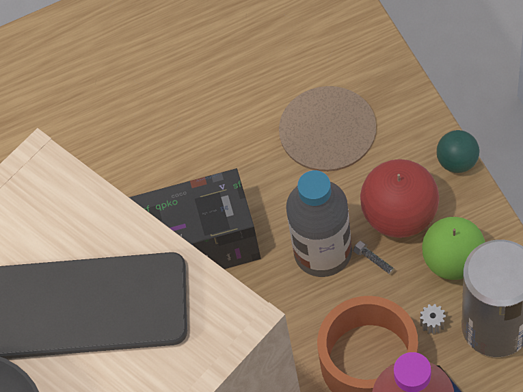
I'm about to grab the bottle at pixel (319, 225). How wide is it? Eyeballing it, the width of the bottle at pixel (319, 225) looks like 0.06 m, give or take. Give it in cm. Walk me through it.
Distance ≈ 149.3 cm
Edge pixels: (289, 226), (348, 220)
Size in the image = √((348 − 289)² + (226 − 220)²) = 59 px
Focal length ≈ 1600 px
Physical size = distance × size in the image ÷ focal length = 149.3 × 59 ÷ 1600 = 5.5 cm
